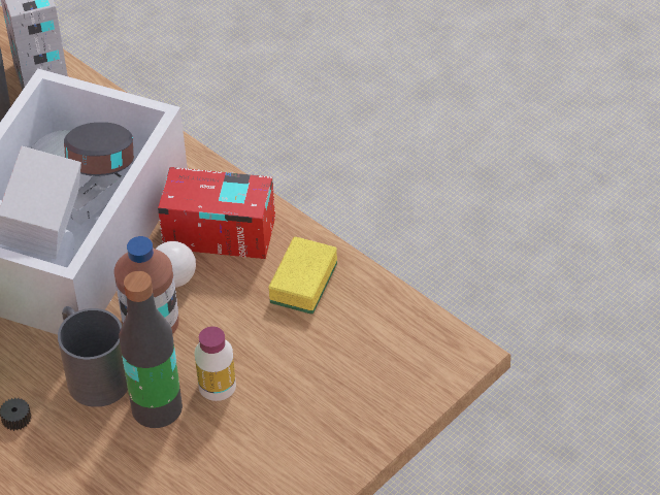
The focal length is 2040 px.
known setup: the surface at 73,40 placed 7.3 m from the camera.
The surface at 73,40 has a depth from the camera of 7.3 m.
